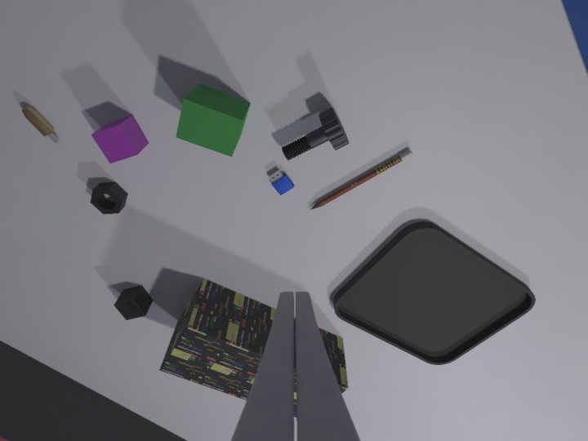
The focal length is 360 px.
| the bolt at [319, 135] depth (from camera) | 346 millimeters. |
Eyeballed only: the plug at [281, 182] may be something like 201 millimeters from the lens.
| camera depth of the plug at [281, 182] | 395 millimeters. |
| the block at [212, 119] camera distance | 309 millimeters. |
